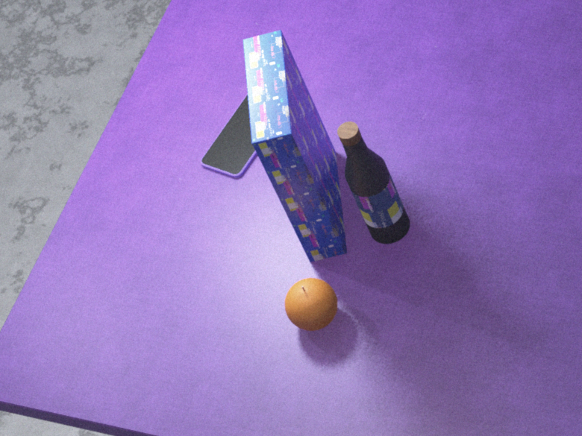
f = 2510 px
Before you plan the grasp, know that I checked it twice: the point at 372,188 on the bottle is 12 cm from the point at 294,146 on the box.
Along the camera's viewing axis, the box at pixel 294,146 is 276 cm out.
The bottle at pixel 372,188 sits 283 cm from the camera.
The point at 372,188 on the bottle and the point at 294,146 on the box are 12 cm apart.
